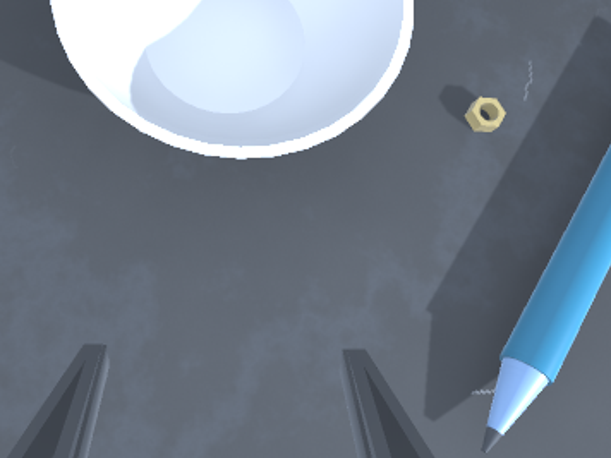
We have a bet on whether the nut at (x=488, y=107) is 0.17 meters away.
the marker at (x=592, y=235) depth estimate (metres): 0.18
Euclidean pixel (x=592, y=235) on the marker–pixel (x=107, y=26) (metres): 0.15
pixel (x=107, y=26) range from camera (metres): 0.16
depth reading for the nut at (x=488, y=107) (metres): 0.2
